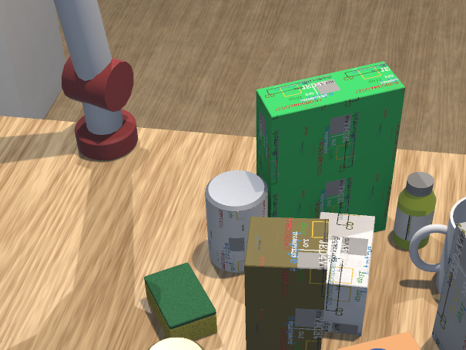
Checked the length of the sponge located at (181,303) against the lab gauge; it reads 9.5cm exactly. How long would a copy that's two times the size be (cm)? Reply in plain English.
That would be 19cm.
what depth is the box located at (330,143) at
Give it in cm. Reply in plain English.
96.1cm.
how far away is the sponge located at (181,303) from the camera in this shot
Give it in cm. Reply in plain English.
Depth: 98.7cm.
